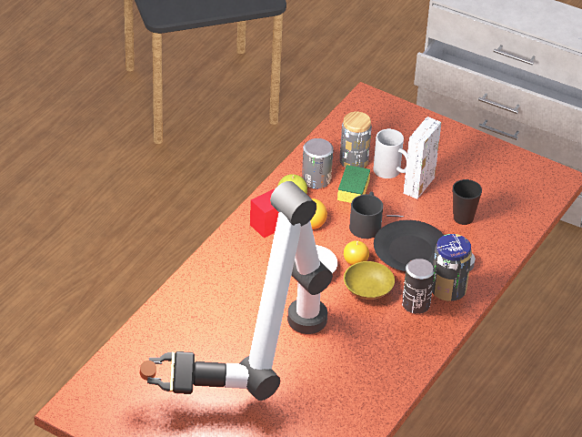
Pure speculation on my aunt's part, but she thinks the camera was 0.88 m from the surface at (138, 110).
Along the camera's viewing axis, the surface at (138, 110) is 5.96 m out.
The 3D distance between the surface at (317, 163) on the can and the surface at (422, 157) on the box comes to 0.26 m.
